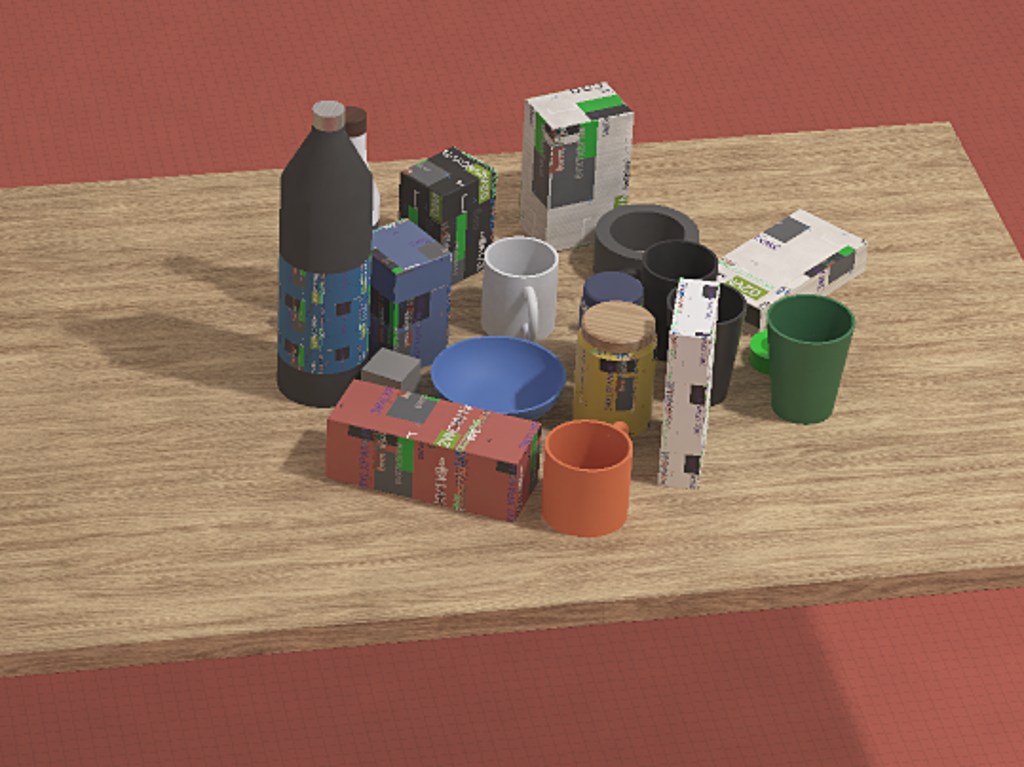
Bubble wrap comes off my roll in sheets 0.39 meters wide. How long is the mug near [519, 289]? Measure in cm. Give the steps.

Distance: about 438.4 cm
Edge pixels: (517, 336), (522, 237)
Apparent span = sqrt((522 - 517)^2 + (336 - 237)^2) = 99 px
Focal length: about 4450 px
Physical span = distance * apparent span / focal length = 438.4 * 99 / 4450 = 9.8 cm
